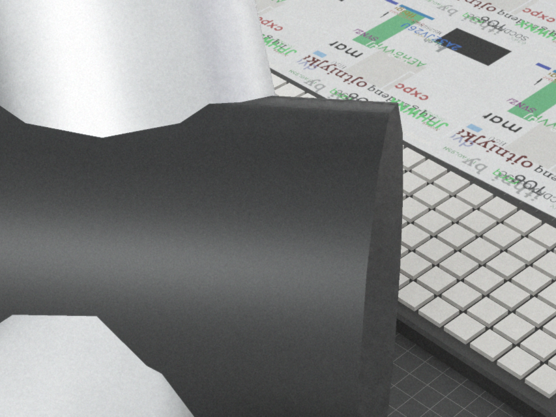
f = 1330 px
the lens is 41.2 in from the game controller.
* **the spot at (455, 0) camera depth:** 105.7 in
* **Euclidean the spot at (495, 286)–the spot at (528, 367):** 2.7 in
